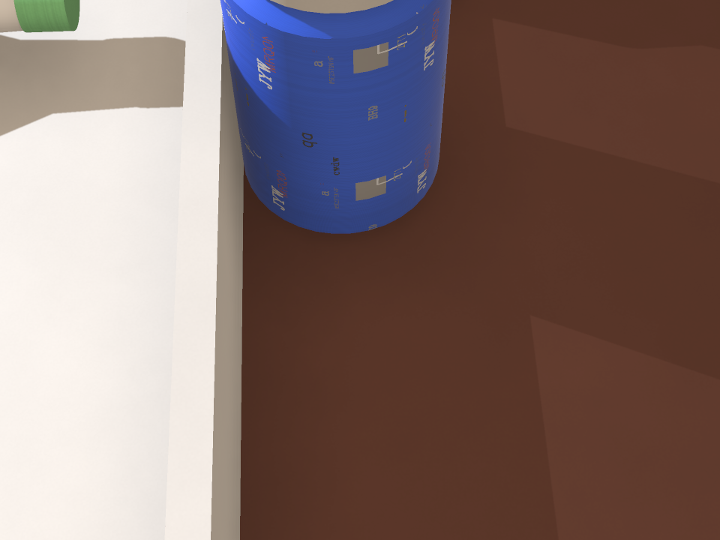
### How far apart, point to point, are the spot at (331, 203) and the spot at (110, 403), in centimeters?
approx. 9.4cm

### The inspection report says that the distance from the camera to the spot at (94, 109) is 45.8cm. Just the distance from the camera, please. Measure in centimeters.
45.8cm

